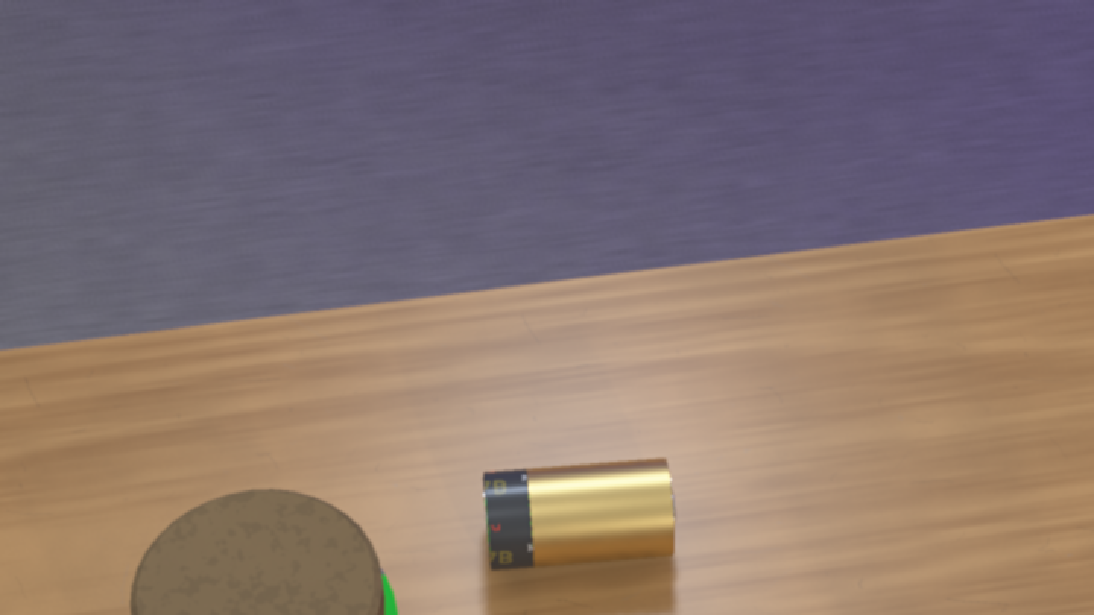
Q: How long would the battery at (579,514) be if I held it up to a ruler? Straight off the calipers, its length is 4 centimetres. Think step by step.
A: Real span = 4.0 cm (as stated)
No estimate is needed, so the answer is 4.0 cm.
